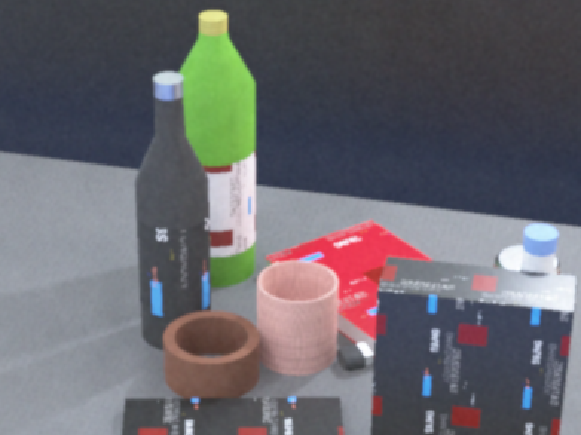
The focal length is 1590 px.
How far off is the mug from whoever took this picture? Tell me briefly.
In camera coordinates, the mug has a depth of 5.3 feet.
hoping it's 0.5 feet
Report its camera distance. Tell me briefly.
Relative to the camera, the mug sits at a depth of 5.3 feet.
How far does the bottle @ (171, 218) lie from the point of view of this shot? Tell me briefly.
The depth of the bottle @ (171, 218) is 5.3 feet.
